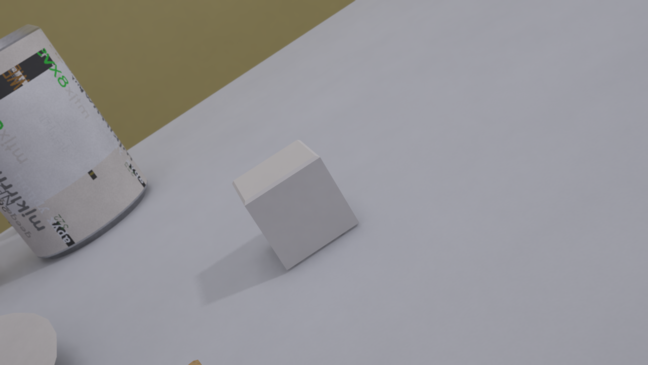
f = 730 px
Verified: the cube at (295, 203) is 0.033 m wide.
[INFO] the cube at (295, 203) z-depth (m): 0.275
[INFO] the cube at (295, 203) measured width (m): 0.033
